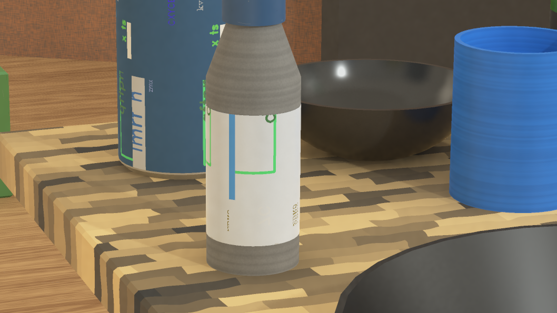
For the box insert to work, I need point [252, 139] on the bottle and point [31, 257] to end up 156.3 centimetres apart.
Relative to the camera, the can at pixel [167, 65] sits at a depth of 98.5 centimetres.
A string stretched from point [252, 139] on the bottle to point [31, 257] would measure 189.3 centimetres.
